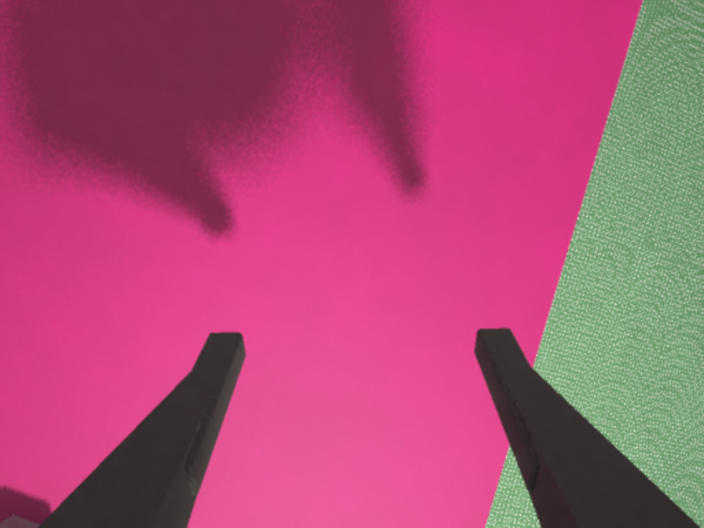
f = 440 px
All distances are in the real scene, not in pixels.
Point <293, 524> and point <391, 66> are 17 centimeters apart.
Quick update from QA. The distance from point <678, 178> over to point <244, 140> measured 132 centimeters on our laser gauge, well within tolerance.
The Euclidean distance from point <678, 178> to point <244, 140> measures 132 centimeters.
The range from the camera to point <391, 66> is 16 centimeters.
